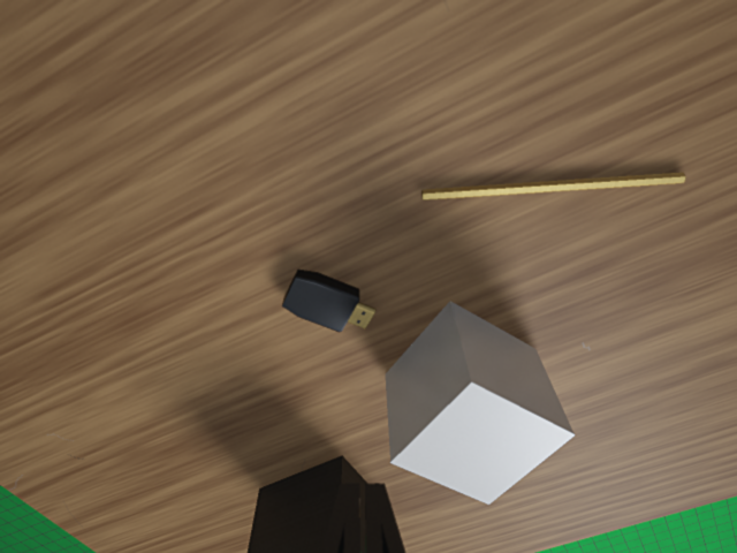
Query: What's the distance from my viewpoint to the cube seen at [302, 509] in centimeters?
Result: 19.1 cm
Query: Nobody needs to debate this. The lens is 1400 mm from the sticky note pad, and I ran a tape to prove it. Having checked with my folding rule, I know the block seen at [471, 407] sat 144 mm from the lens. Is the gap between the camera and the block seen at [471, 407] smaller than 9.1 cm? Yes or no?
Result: no
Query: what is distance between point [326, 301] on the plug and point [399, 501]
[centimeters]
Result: 11.7 cm
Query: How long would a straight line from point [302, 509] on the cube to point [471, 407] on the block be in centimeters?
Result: 9.4 cm
